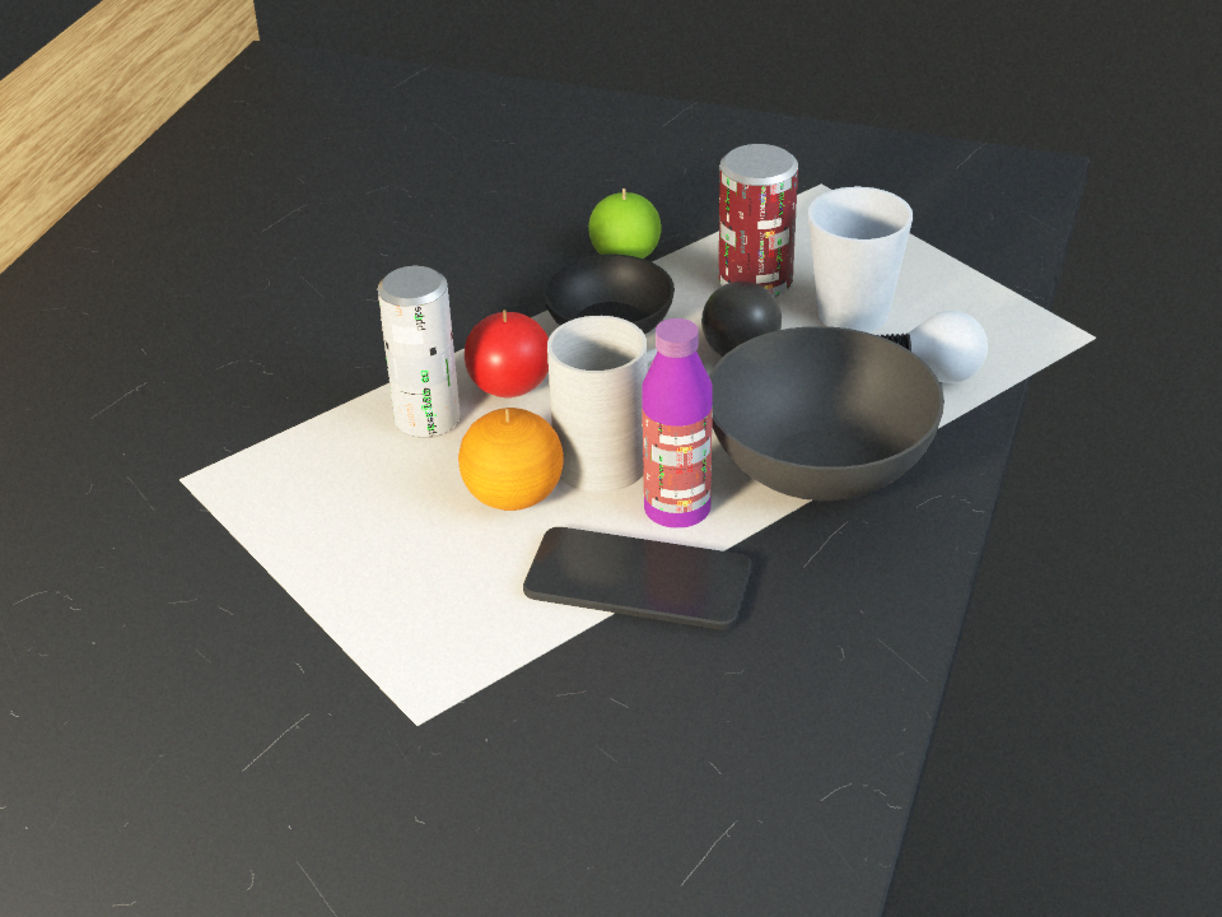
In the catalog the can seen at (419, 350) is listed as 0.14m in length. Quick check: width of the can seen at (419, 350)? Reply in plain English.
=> 0.05m wide.
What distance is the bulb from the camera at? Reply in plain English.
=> That's 1.45m.
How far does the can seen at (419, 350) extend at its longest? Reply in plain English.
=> No need to estimate: it's 0.14m.
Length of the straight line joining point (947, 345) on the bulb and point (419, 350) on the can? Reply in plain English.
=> Straight line: 0.42m.
